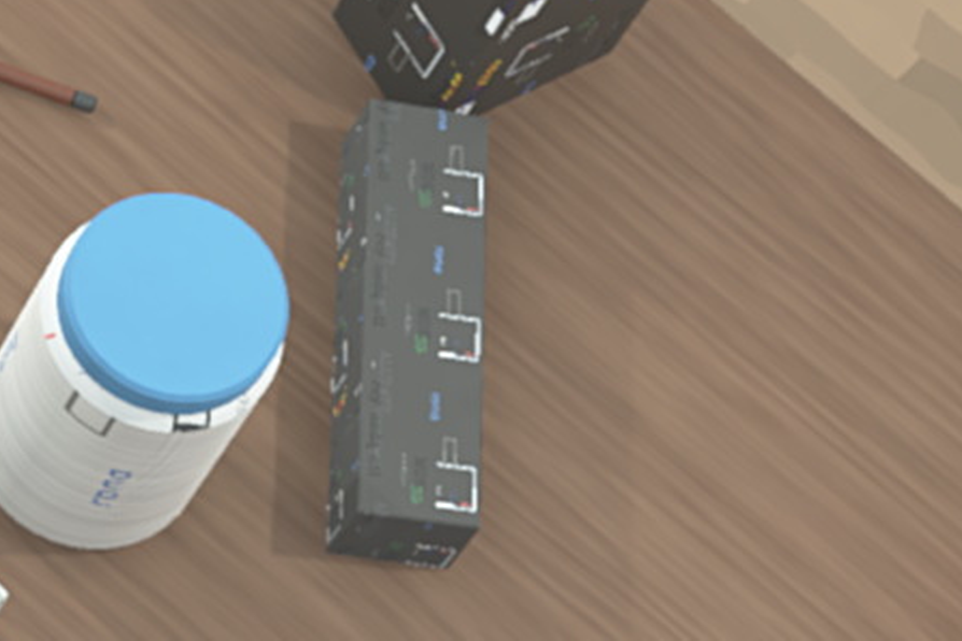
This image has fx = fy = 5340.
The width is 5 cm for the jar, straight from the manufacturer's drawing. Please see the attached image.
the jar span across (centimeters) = 5
